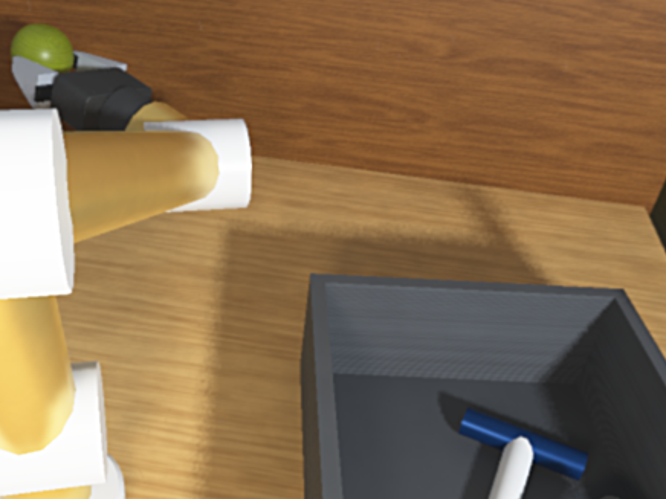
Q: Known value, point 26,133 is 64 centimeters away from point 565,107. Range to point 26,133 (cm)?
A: roughly 23.3 centimeters
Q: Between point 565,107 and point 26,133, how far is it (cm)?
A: 64 centimeters
